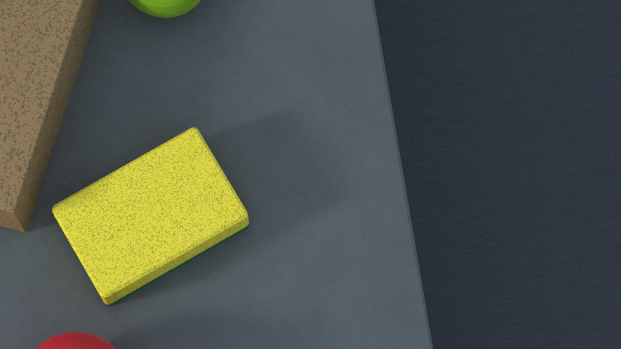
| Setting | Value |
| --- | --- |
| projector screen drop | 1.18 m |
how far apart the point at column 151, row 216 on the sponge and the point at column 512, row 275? 0.76 m
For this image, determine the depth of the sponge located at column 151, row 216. 1.55 m
